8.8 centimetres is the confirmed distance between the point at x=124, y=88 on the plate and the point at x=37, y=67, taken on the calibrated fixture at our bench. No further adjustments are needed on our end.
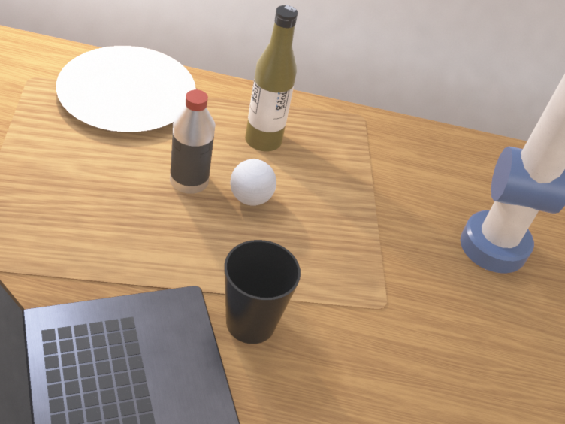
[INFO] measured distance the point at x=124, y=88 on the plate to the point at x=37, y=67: 8.8 centimetres.
